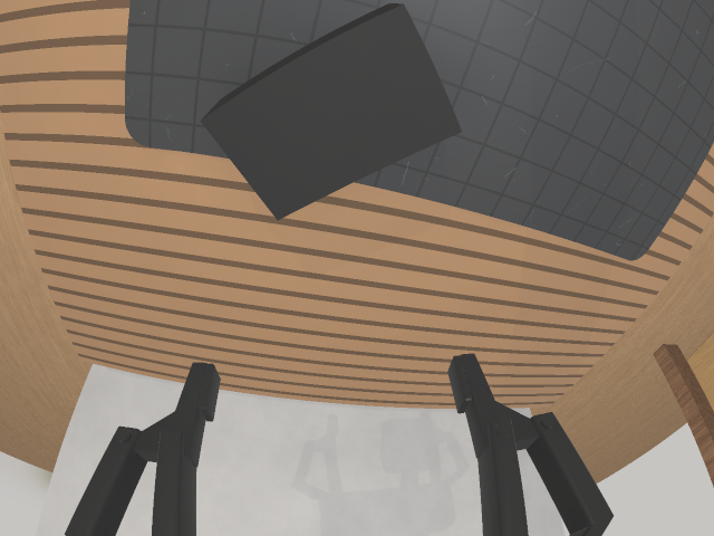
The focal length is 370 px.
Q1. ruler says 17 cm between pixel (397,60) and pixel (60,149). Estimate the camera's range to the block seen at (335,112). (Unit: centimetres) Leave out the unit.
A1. 12.2

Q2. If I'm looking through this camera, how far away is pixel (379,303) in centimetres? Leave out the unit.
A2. 23

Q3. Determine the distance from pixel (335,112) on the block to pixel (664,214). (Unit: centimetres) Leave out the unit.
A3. 23.2

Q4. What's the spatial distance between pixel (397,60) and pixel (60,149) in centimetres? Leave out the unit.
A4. 17

